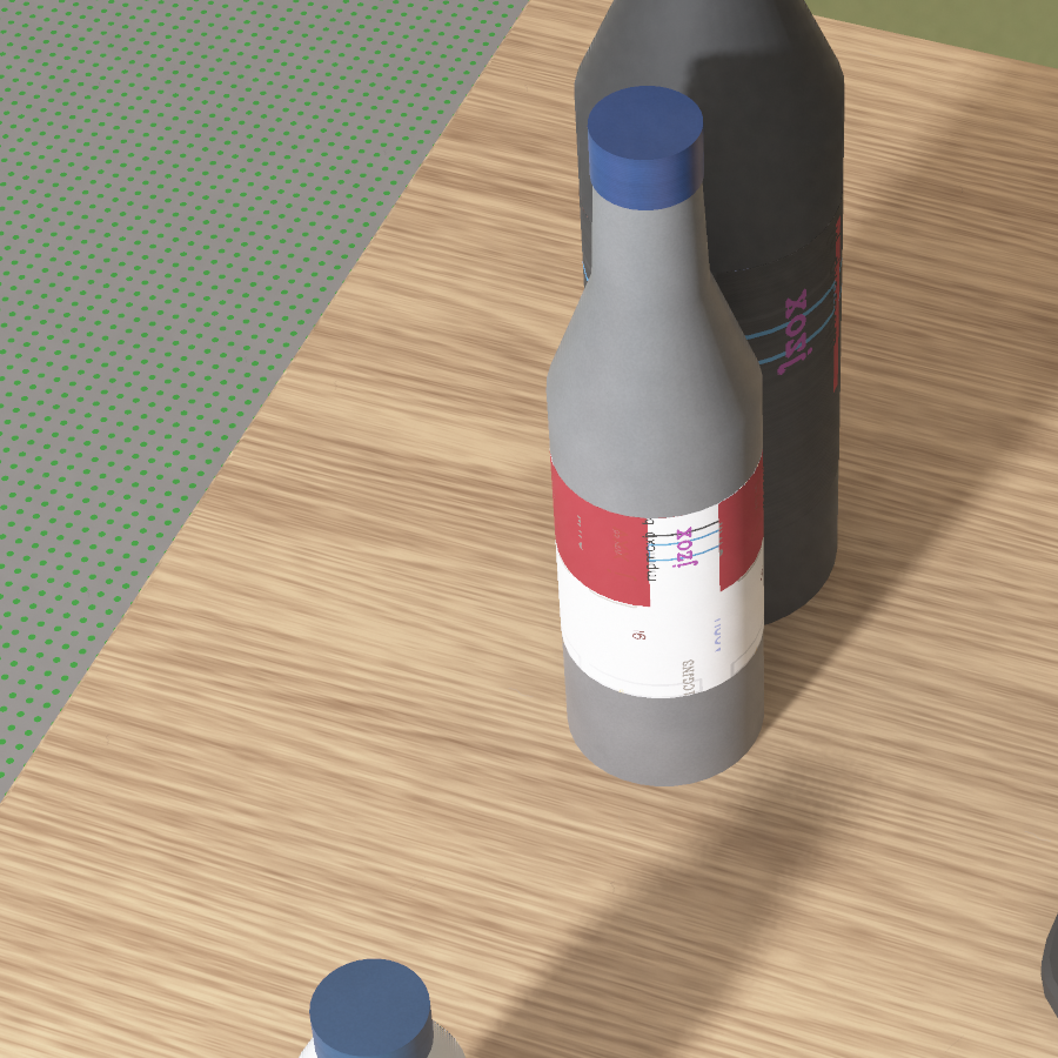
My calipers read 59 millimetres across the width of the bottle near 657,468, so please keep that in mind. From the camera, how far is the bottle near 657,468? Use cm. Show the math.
True size = 5.9 cm (from the question)
Opposite edges: (549, 436), (762, 435)
Size in pixels = √((762 - 549)² + (436 - 435)²) = 213 px
Focal length ≈ 3620 px
Depth = focal length × true size / size in pixels = 3620 × 5.9 / 213 = 100.3 cm
